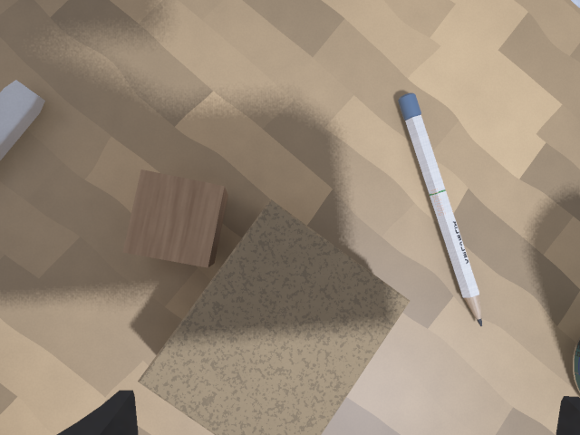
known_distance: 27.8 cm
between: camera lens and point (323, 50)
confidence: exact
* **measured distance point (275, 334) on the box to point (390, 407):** 10.7 cm.
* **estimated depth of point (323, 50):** 27.8 cm.
